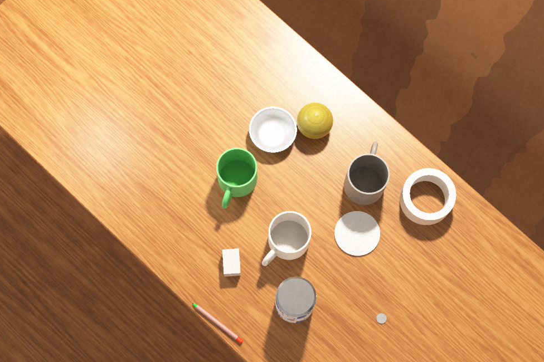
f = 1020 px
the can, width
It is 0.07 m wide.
It's 0.07 m.
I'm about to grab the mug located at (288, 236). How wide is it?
0.07 m wide.
